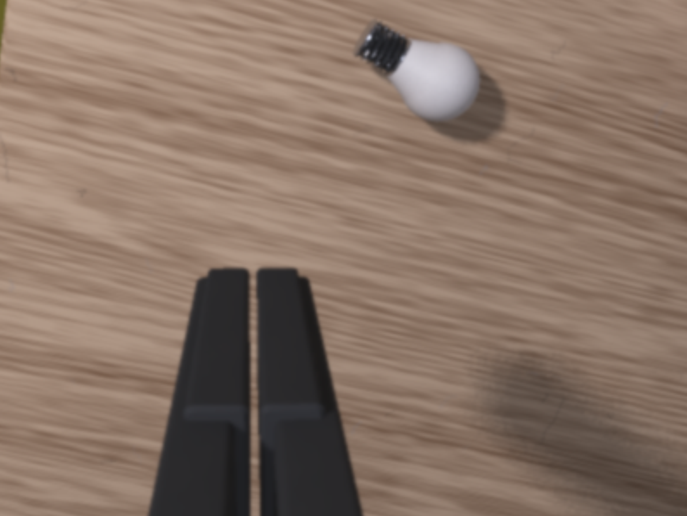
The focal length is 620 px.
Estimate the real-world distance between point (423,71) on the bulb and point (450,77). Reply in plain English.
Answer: The vector from point (423,71) on the bulb to point (450,77) has a length of 0.7 cm.
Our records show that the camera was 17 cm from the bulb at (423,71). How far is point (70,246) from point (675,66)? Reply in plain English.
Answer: Taking depth into account, point (70,246) and point (675,66) are 19.7 cm apart.
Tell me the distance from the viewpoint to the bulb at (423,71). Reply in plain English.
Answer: The bulb at (423,71) is at a depth of 17 cm.
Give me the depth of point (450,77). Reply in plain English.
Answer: The depth at point (450,77) is 16.9 cm.
